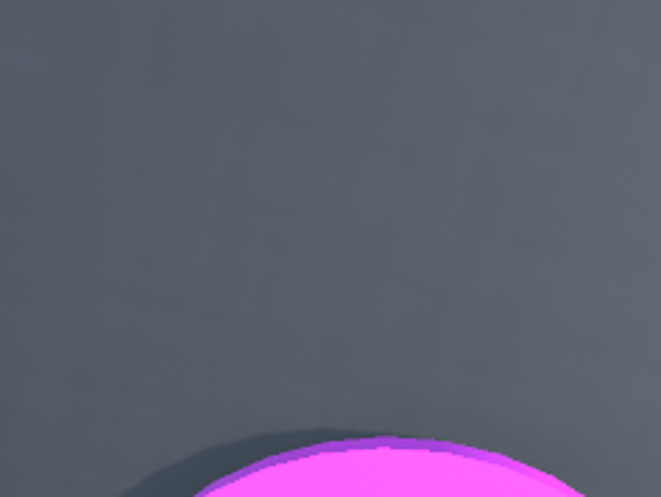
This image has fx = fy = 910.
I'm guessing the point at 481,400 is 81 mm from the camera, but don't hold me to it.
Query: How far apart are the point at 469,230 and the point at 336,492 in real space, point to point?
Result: Roughly 40 mm.
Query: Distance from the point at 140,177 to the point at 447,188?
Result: Roughly 39 mm.
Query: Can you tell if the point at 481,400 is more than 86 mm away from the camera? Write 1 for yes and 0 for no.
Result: 1
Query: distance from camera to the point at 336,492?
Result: Roughly 123 mm.
